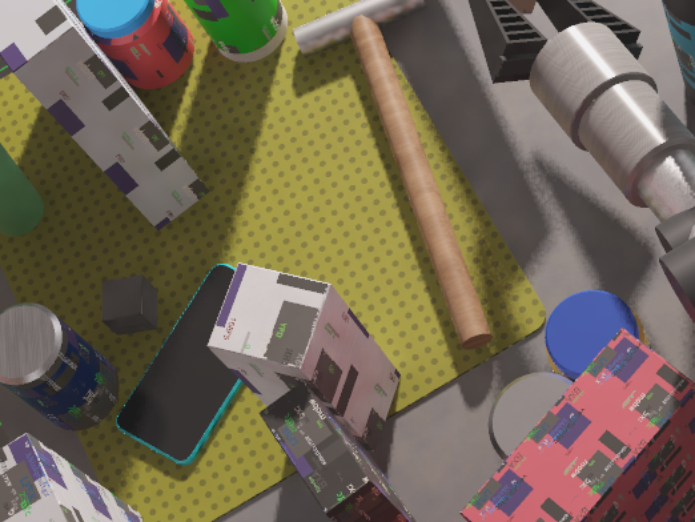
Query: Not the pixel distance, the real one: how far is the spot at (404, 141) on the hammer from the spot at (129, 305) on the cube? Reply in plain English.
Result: roughly 0.26 metres
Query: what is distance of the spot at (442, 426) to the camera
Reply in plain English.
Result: Depth: 1.53 metres.
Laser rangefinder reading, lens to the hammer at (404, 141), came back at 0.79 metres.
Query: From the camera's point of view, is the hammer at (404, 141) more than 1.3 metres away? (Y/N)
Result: N
